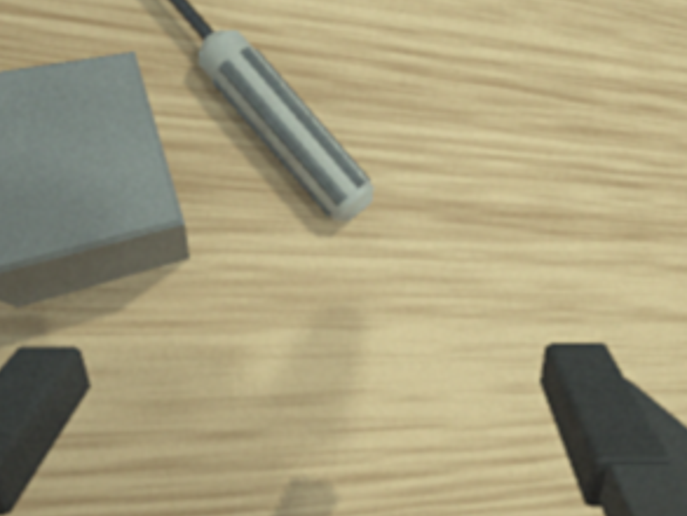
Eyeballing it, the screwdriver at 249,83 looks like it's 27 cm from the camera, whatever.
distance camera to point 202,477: 15.1 cm
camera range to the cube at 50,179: 11.6 cm
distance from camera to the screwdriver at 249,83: 15.6 cm
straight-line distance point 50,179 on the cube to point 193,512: 8.7 cm
